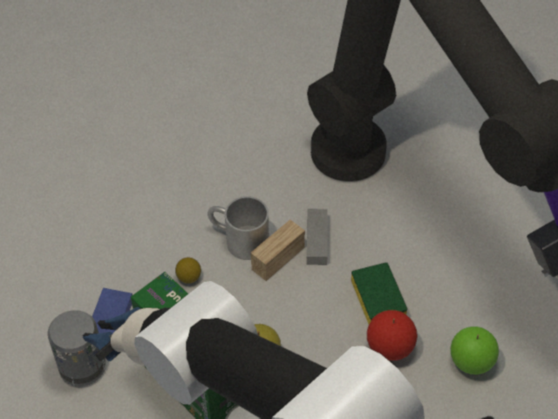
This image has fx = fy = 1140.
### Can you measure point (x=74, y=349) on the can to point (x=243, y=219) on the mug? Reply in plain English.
The distance from point (x=74, y=349) on the can to point (x=243, y=219) on the mug is 0.4 metres.

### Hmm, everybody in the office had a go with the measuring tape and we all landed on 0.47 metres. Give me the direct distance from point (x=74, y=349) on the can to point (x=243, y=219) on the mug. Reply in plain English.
The direct distance between point (x=74, y=349) on the can and point (x=243, y=219) on the mug works out to 0.47 metres.

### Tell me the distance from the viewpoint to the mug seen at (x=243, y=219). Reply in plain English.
Seen from the camera, the mug seen at (x=243, y=219) lies at a depth of 2.28 metres.

